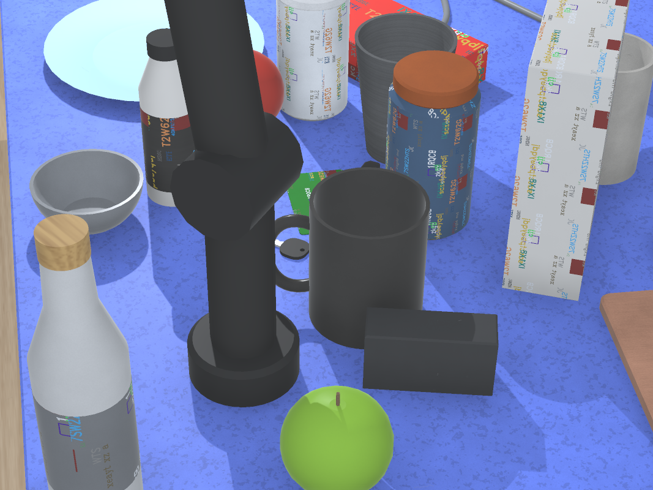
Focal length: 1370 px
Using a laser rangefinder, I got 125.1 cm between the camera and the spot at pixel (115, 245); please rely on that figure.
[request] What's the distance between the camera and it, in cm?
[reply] 125.1 cm
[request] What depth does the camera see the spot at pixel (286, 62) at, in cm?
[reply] 138.1 cm
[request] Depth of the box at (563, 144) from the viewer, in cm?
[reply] 110.4 cm
